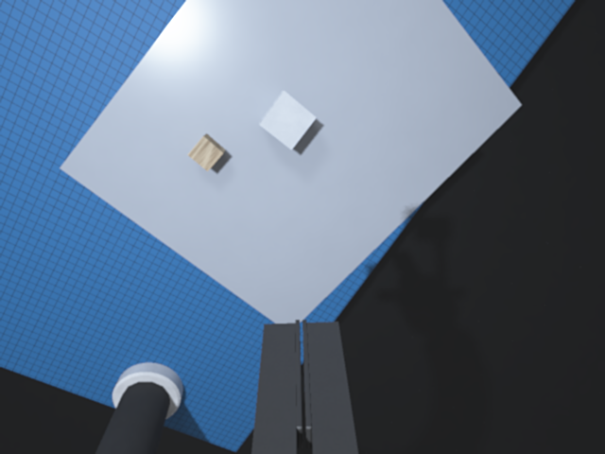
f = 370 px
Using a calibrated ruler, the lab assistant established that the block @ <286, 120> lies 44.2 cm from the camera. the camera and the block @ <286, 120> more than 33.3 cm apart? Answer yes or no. yes
